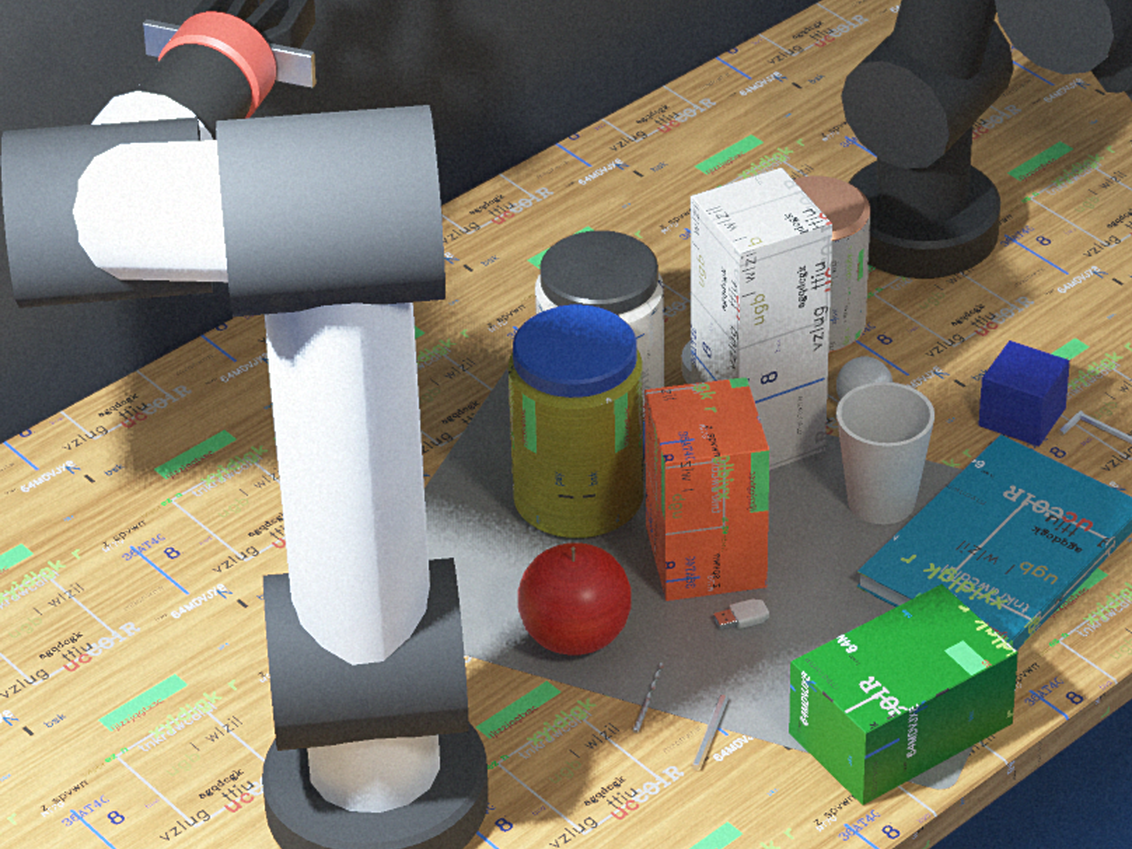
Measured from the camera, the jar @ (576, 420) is 2.37 m away.
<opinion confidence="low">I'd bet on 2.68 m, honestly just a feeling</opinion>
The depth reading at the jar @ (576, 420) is 2.37 m.
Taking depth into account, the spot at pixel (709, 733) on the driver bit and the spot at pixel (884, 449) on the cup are 0.23 m apart.
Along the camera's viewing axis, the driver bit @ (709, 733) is 2.3 m out.
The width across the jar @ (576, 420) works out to 0.09 m.
